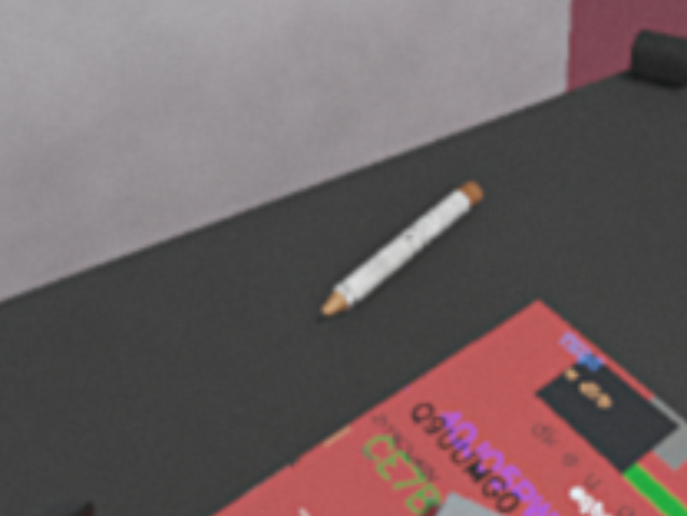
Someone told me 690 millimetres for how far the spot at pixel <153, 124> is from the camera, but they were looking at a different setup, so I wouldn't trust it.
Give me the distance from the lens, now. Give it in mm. 801
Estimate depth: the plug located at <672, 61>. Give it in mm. 518
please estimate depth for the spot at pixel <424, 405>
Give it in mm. 357
